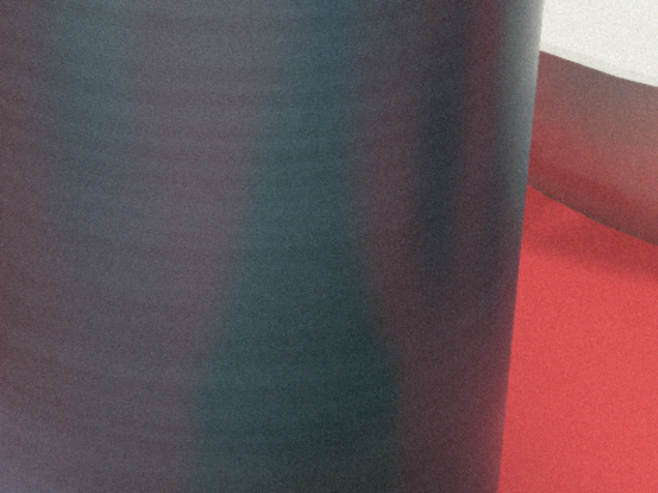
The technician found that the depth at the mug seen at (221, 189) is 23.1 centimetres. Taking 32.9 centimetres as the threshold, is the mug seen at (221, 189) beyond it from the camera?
no
